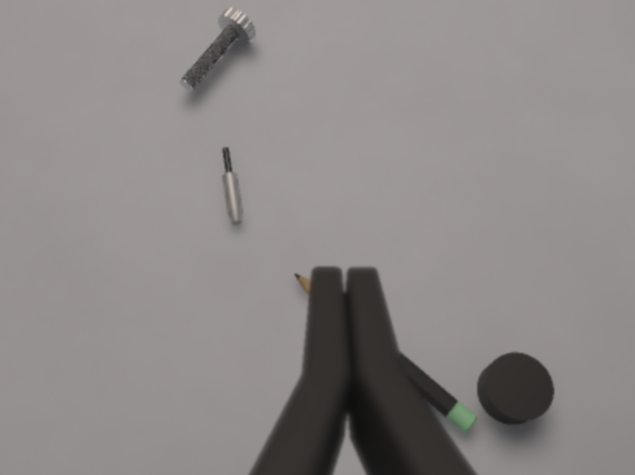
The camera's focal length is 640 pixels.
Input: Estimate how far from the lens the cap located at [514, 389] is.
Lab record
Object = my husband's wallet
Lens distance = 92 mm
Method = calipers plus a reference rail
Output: 289 mm
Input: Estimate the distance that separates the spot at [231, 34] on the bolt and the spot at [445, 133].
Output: 138 mm
